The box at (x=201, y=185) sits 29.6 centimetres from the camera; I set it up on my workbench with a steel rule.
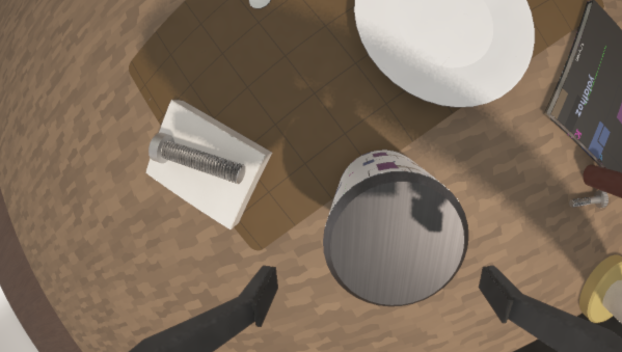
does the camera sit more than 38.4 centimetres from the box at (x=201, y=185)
No
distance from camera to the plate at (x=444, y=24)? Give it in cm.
24.5 centimetres
